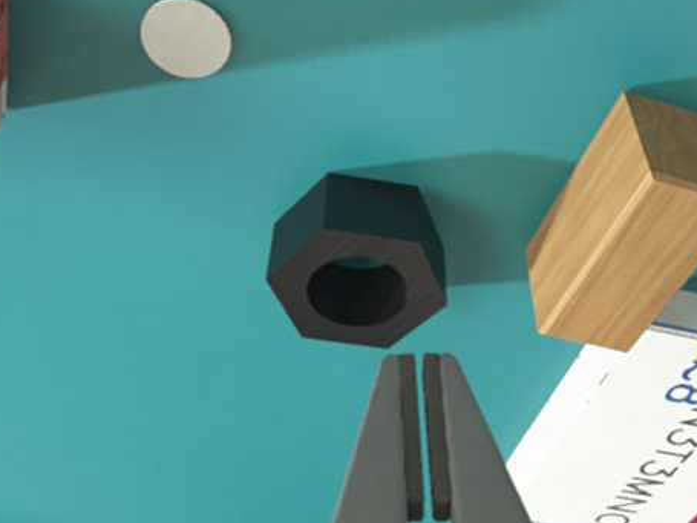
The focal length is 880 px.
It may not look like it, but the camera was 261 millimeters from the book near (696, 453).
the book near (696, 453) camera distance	261 millimeters
